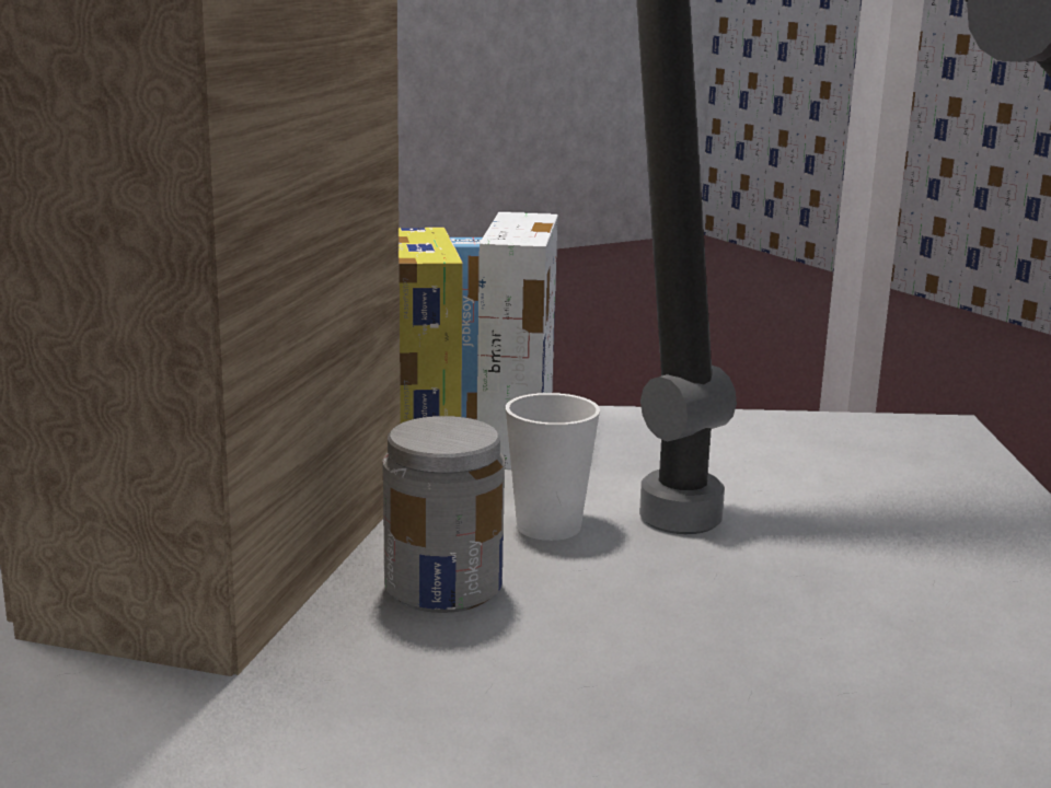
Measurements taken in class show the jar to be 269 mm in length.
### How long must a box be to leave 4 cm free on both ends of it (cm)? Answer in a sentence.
Going by the figure you gave, it's 34.9 cm.

